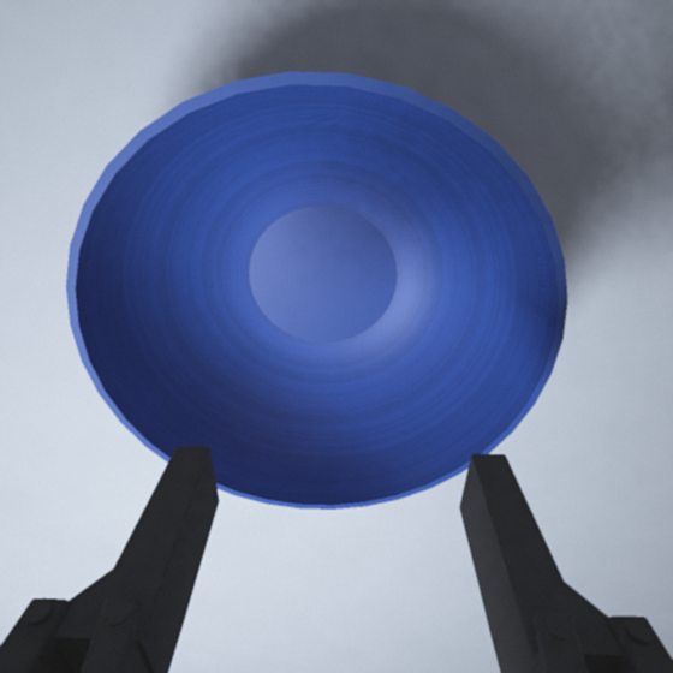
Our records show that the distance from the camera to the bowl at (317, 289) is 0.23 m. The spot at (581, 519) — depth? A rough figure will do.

0.33 m.

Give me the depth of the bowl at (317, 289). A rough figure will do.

0.23 m.

